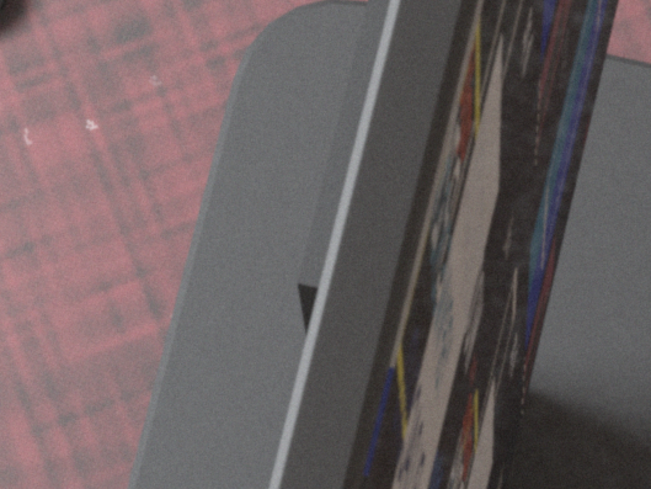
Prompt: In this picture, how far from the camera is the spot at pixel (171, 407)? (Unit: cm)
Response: 90.6

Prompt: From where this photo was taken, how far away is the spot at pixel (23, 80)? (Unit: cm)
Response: 93.9

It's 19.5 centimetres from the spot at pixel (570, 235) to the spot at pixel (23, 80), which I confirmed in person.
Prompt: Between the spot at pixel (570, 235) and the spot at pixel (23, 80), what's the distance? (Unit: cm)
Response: 19.5

